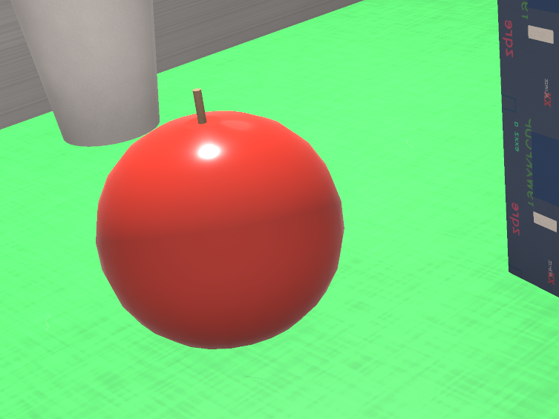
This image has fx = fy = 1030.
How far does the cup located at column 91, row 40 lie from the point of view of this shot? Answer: I'd estimate 18.8 inches.
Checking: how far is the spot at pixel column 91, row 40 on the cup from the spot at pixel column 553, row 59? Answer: My estimate is 10 inches.
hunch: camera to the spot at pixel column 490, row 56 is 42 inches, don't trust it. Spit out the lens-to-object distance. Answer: Its depth is about 22 inches.
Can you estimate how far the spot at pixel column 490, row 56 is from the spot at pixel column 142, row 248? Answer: They're about 12.8 inches apart.
